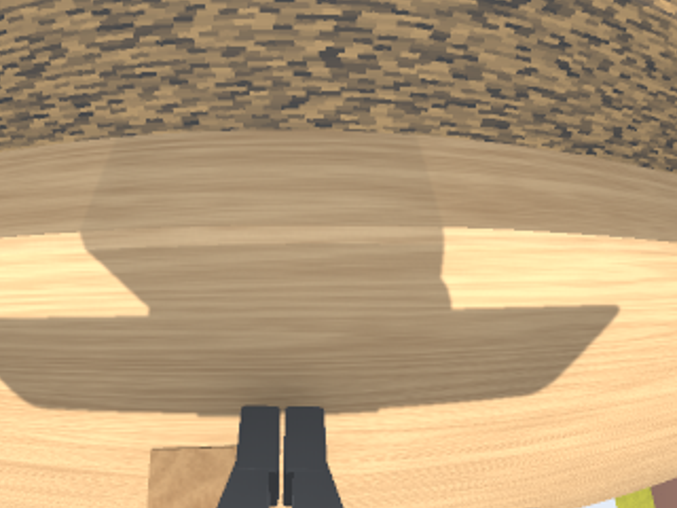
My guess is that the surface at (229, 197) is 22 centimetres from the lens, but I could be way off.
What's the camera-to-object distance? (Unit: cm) 7.1 centimetres
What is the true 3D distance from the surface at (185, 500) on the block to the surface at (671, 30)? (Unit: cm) 98.4 centimetres
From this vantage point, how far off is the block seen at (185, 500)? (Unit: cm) 12.4 centimetres
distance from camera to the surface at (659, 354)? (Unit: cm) 12.2 centimetres
